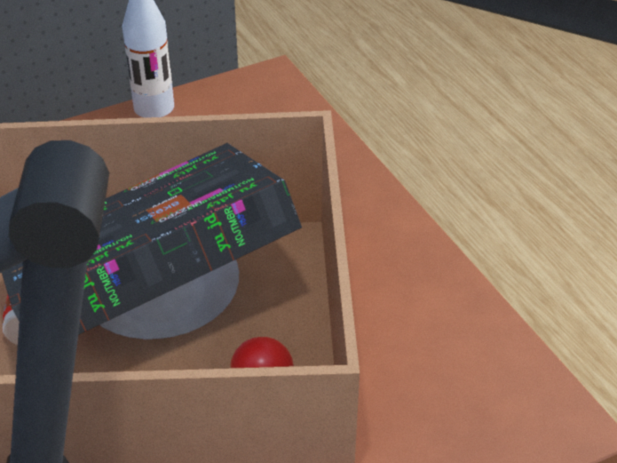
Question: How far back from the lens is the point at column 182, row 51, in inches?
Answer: 70.9

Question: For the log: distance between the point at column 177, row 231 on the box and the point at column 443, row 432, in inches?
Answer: 13.9

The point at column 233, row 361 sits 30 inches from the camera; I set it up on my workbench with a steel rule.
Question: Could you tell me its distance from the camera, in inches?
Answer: 30

